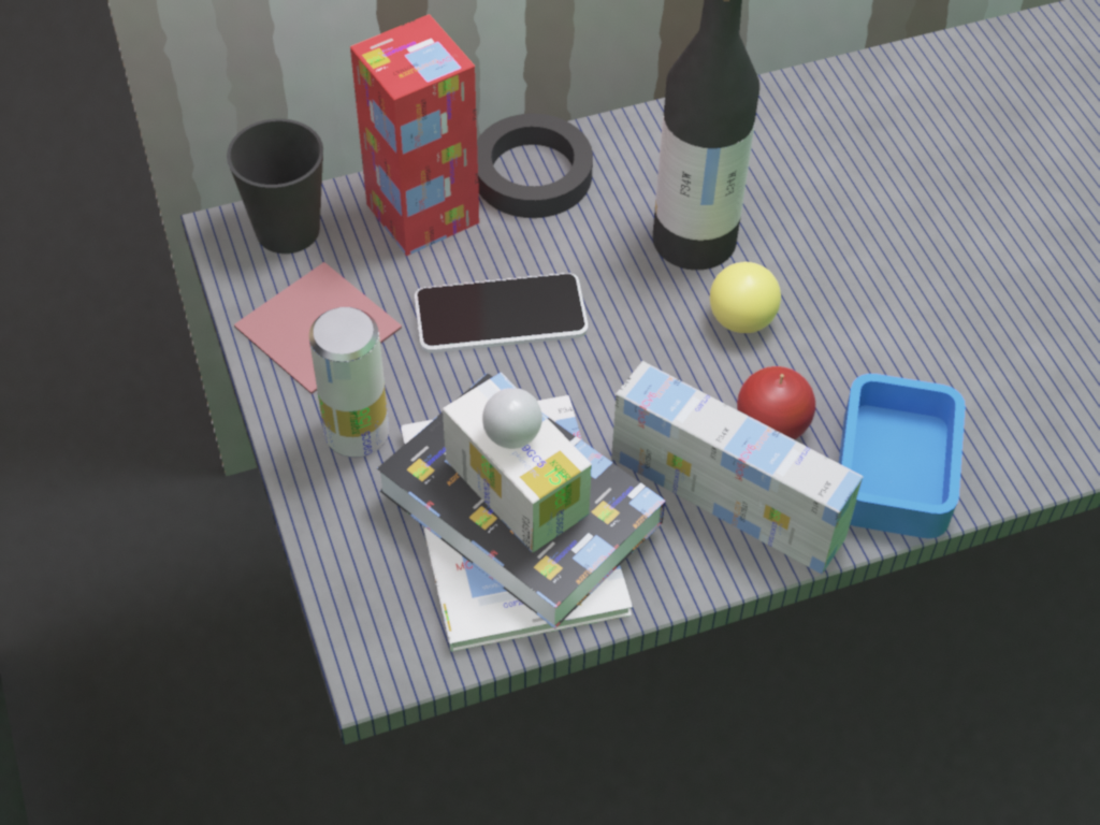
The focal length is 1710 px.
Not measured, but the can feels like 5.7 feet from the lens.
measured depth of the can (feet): 4.3
